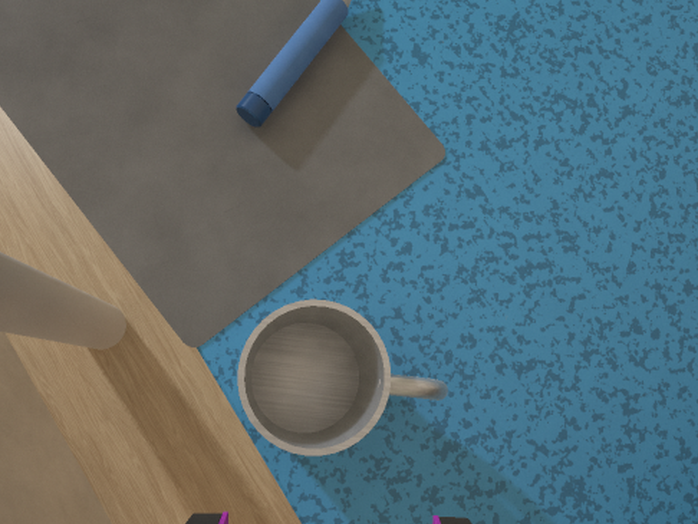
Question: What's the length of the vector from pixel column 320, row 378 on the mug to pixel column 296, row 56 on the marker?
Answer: 19.7 centimetres

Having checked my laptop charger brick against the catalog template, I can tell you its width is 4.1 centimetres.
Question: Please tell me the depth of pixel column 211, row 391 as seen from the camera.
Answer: 111.6 centimetres

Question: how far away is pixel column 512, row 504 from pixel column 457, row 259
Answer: 15 centimetres

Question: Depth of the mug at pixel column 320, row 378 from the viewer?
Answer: 33.3 centimetres

